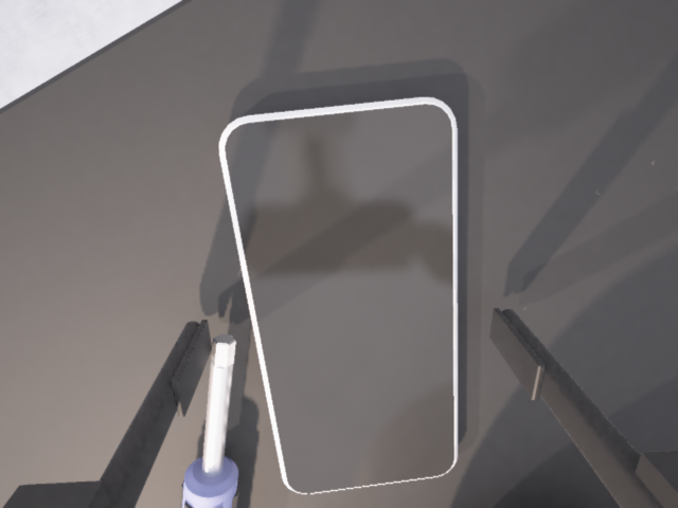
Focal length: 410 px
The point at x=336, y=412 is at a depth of 16.9 centimeters.
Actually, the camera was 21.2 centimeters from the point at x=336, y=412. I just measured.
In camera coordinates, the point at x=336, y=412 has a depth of 21.2 centimeters.
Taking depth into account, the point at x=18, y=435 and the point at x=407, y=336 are 20.8 centimeters apart.
